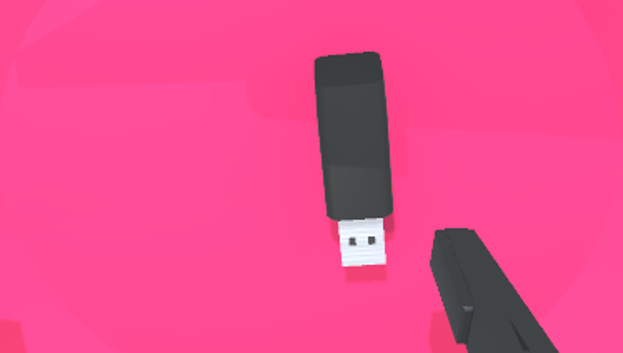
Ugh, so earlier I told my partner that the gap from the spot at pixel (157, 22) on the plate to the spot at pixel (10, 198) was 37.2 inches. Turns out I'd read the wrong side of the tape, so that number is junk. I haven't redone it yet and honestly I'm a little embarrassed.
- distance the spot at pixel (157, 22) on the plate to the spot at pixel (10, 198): 1.9 inches
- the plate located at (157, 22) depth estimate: 7.2 inches
